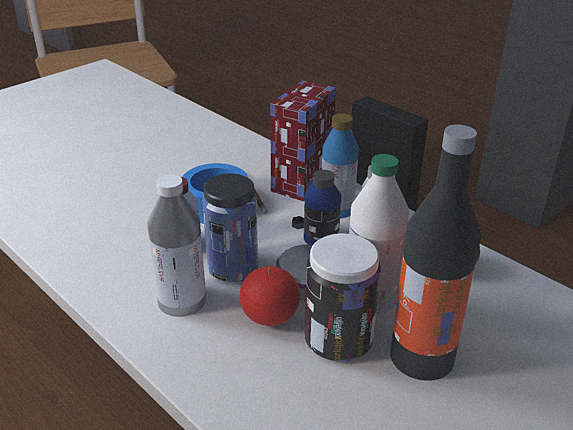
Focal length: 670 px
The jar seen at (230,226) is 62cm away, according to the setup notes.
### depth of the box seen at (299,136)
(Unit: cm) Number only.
74

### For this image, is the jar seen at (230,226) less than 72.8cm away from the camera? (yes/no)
Yes

